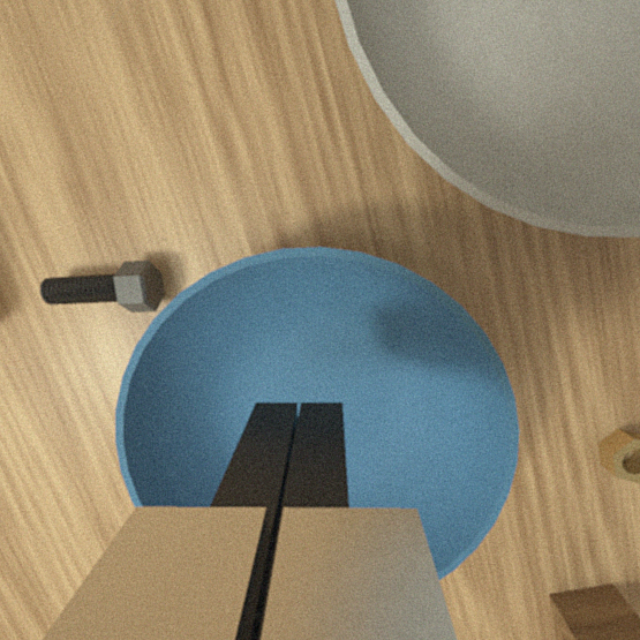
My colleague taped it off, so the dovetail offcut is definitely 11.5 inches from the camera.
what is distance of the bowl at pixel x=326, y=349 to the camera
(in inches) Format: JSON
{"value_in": 6.7}
